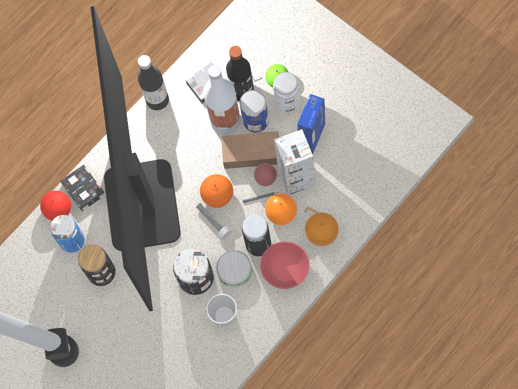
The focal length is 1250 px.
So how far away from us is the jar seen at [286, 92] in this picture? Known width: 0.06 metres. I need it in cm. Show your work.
Real span = 6.0 cm (as stated)
Opposite edges: (274, 93), (298, 91)
Span in the image = sqrt((298 - 274)^2 + (93 - 91)^2) = 24 px
Distance from the camera = focal length * real span / span in the image = 1250 * 6.0 / 24 = 312.5 cm
